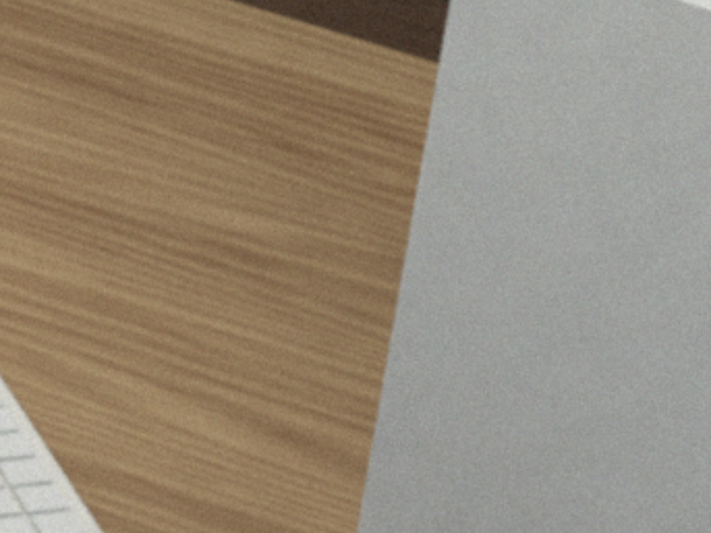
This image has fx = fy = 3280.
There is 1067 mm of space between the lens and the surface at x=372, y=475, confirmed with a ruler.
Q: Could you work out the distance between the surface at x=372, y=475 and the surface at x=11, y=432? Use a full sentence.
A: In the real scene, the surface at x=372, y=475 and the surface at x=11, y=432 are separated by 247 mm, point to point.
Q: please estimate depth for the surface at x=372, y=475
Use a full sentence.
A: The camera sees the surface at x=372, y=475 at a depth of 1067 mm.
